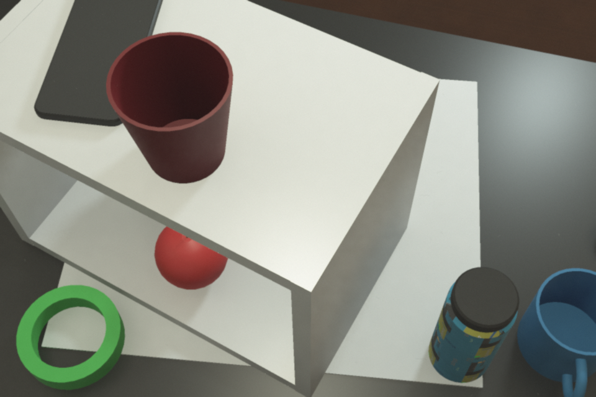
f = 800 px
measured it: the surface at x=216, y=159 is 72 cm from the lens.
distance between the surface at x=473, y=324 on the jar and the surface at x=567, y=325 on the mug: 24 cm
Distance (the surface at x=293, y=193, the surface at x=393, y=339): 33 cm
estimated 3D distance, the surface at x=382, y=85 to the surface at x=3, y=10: 75 cm
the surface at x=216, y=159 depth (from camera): 72 cm
